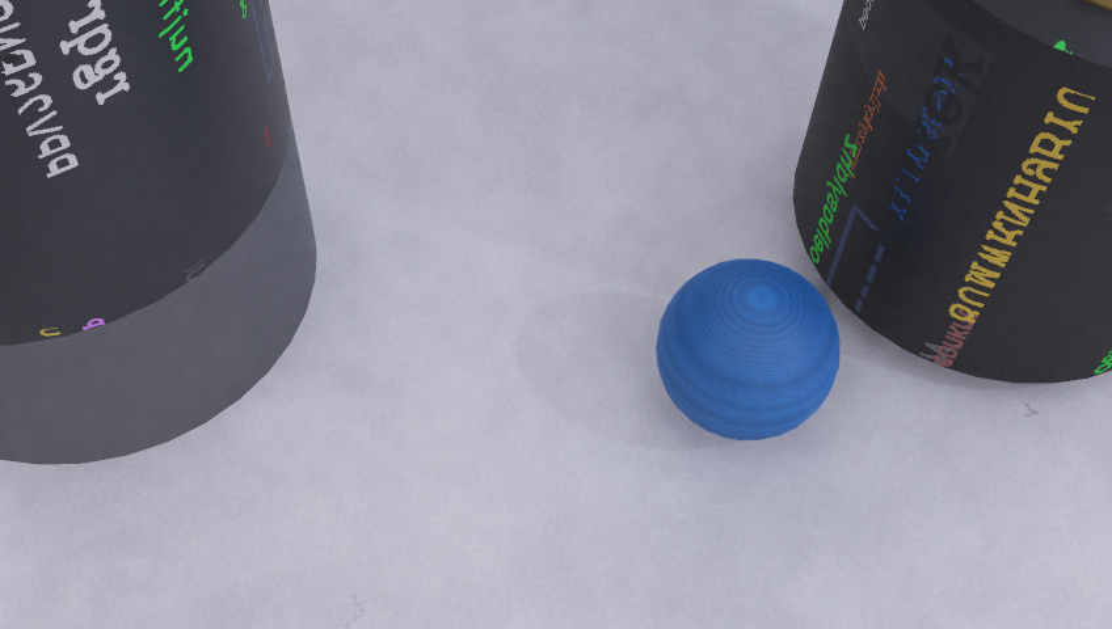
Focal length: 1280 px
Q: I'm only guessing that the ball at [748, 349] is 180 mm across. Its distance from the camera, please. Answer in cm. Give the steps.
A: Actual size ≈ 3.2 cm
Edge pixels: (683, 285), (812, 413)
Size in the image = √((812 - 683)² + (413 - 285)²) = 182 px
Distance from the camera = focal length · actual size / size in the image = 1280 · 3.2 / 182 = 22.5 cm
